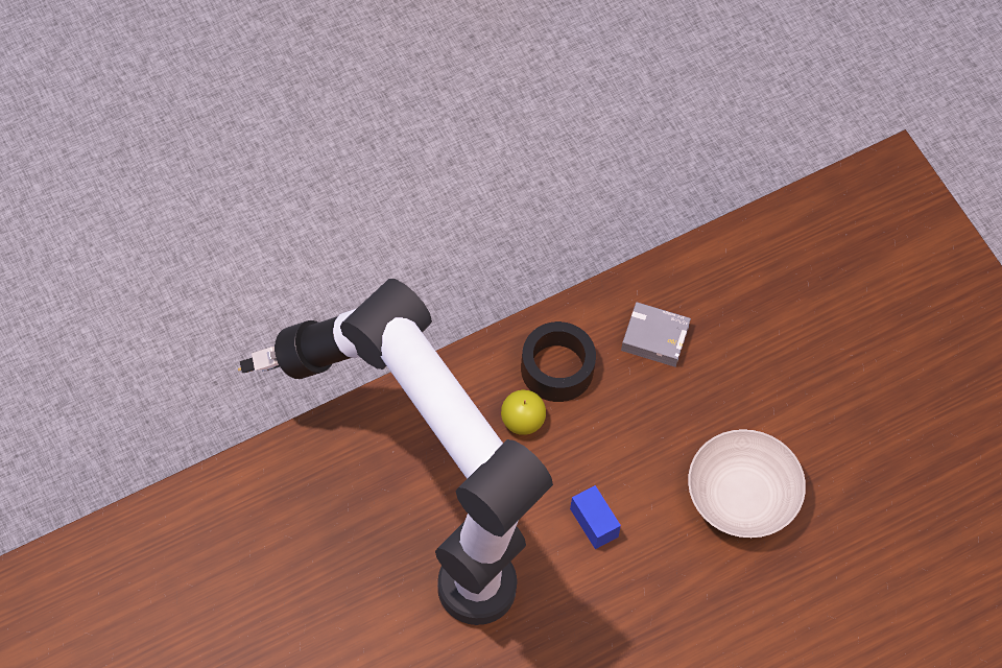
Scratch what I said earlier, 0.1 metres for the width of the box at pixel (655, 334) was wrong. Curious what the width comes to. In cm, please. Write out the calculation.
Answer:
Depth ≈ 386.6 cm
Edge pixels: (628, 326), (682, 342)
Size in the image = sqrt((682 - 628)^2 + (342 - 326)^2) = 56 px
Focal length ≈ 2630 px
Real size = depth * size in the image / focal length = 386.6 * 56 / 2630 = 8.2 cm
